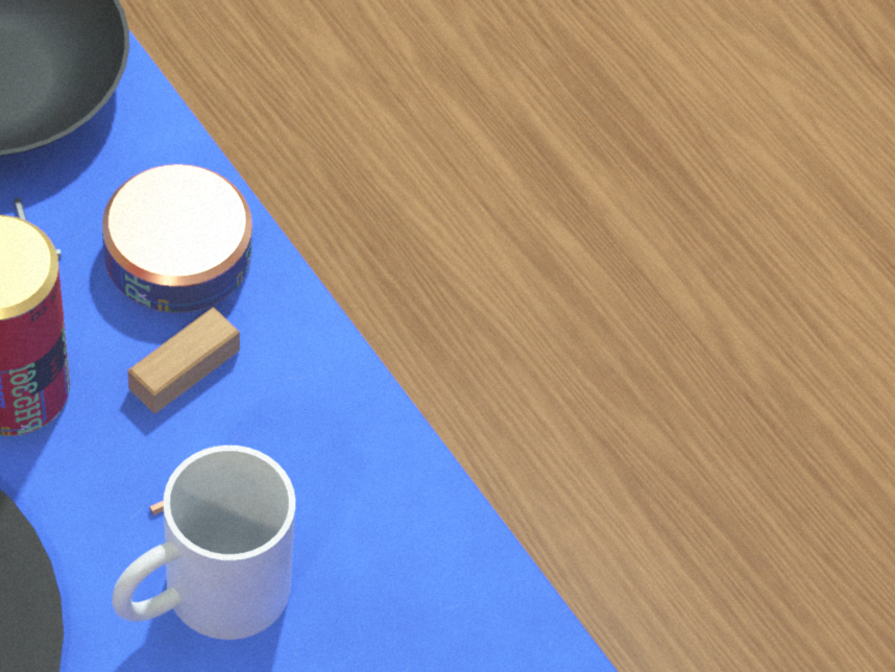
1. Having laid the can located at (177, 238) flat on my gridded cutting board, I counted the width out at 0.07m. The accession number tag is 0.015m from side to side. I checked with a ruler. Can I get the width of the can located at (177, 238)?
0.07m
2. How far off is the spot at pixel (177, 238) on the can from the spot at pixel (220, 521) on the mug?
0.14m
